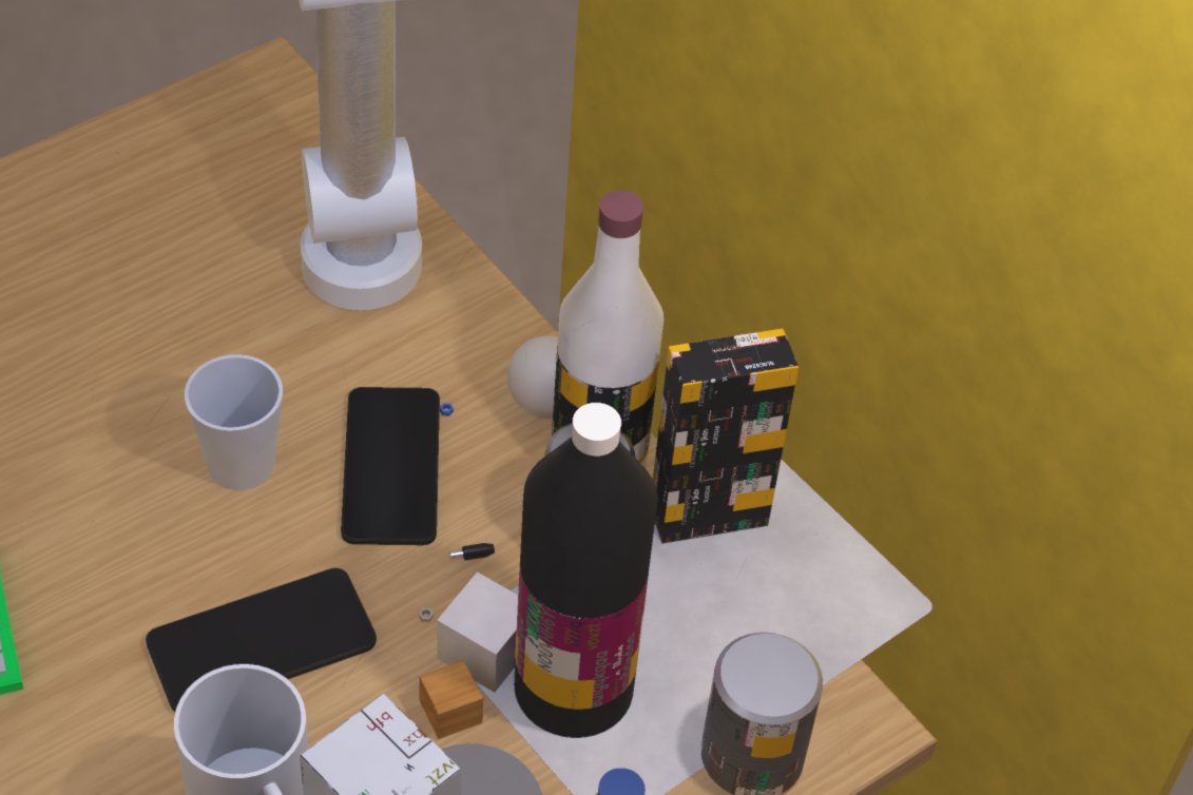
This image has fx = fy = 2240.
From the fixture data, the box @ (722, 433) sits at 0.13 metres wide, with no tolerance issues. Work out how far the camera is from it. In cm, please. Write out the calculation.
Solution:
Real size ~ 13.0 cm (given)
Edge pixels: (658, 428), (783, 443)
Size in pixels = sqrt((783 - 658)**2 + (443 - 428)**2) = 126 px
Depth = focal length * real size / size in pixels = 2240 * 13.0 / 126 = 231.1 cm
